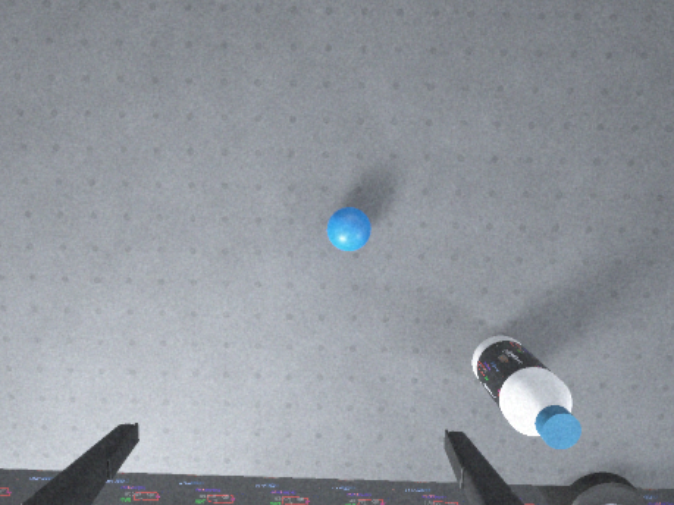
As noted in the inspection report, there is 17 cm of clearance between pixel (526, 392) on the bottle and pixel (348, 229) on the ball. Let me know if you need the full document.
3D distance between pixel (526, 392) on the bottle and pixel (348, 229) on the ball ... 17 cm.
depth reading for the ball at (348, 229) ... 34.4 cm.
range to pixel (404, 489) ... 124 cm.
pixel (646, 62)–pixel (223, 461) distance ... 49.5 cm.
